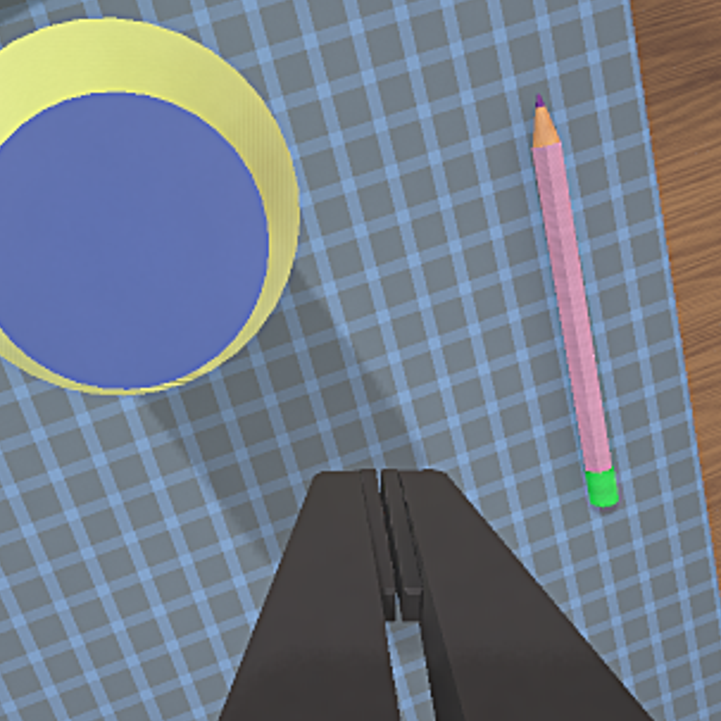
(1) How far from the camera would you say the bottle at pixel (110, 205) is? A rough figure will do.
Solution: 0.08 meters
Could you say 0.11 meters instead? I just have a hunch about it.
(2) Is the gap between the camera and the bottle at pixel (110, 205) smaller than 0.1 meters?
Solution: yes
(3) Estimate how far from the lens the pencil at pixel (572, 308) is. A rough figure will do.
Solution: 0.26 meters
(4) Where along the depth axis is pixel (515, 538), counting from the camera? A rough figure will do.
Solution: 0.29 meters
